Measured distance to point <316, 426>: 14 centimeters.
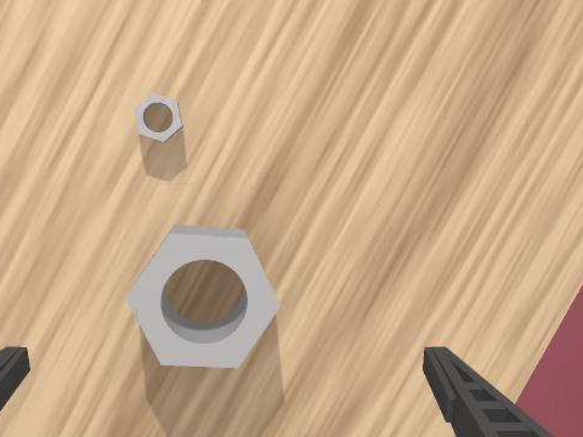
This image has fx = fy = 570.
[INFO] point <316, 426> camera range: 14 centimeters
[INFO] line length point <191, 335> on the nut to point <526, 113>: 9 centimeters
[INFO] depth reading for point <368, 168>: 13 centimeters
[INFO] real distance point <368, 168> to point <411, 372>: 5 centimeters
